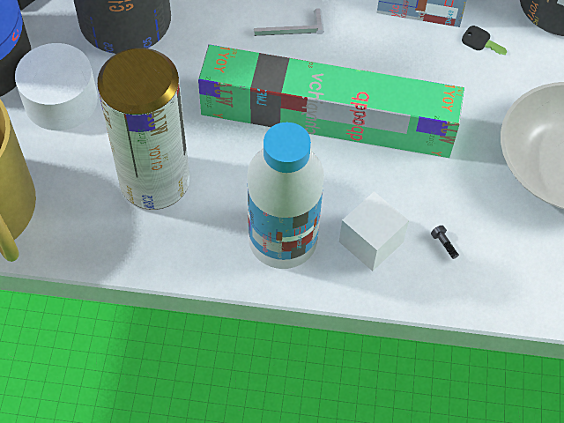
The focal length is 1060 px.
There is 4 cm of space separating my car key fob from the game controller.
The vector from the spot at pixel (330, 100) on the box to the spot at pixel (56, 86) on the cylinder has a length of 20.8 cm.
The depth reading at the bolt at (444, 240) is 77.6 cm.
